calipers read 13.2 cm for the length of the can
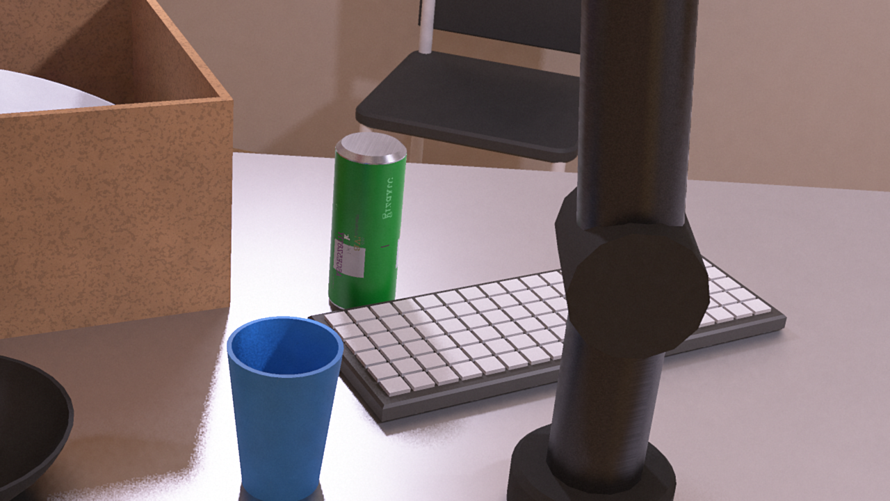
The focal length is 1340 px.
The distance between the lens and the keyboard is 99.5 cm.
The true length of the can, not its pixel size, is 13.2 cm.
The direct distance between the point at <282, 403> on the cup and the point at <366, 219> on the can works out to 24.3 cm.
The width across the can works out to 5.2 cm.
